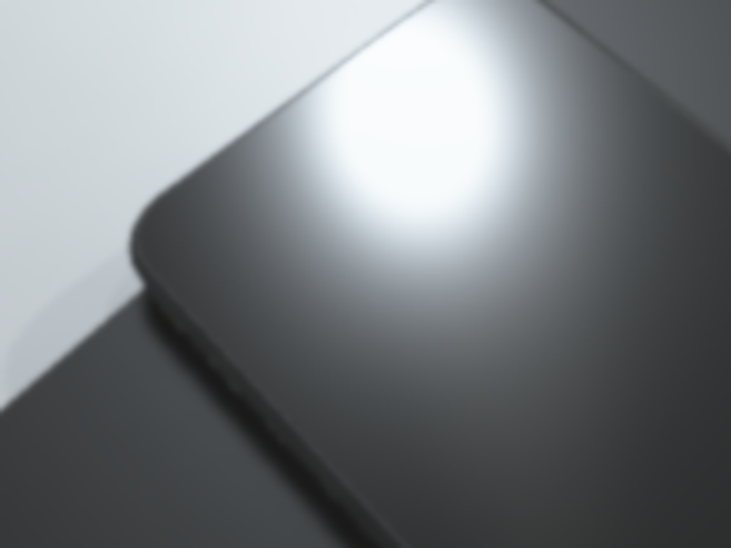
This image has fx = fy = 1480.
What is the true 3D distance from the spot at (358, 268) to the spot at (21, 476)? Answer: ~5.2 centimeters.
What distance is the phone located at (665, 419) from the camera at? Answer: ~18.3 centimeters.
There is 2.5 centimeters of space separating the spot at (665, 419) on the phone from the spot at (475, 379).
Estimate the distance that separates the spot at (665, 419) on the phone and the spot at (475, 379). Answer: 2.5 centimeters.
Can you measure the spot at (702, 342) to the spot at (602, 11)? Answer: ~6.6 centimeters.
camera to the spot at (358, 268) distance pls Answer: ~20.2 centimeters.
